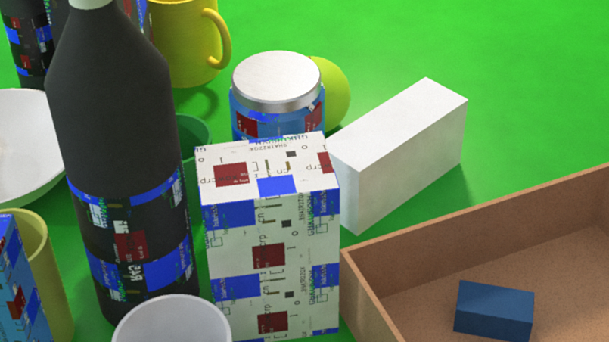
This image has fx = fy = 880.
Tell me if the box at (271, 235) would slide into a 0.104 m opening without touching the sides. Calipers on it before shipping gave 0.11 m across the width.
No.
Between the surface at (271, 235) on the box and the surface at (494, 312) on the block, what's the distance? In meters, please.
Around 0.22 m.
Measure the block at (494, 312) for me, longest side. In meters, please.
Around 0.066 m.
